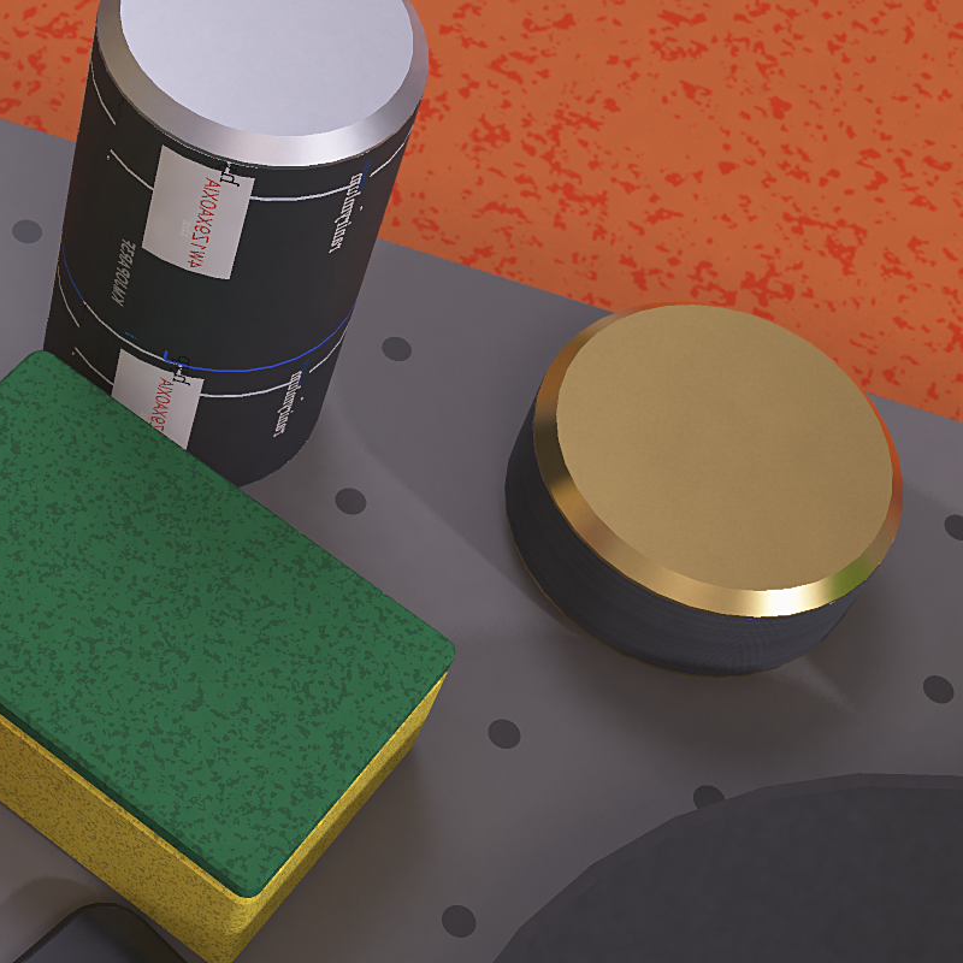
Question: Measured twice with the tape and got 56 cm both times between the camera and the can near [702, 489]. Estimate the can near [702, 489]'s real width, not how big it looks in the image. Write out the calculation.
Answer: Distance from the camera = 56.0 cm (your figure)
Edge pixels: (530, 405), (872, 575)
Size in pixels = √((872 − 530)² + (575 − 405)²) = 382 px
Focal length ≈ 2540 px
Real size = distance from the camera × size in pixels / focal length = 56.0 × 382 / 2540 = 8.4 cm
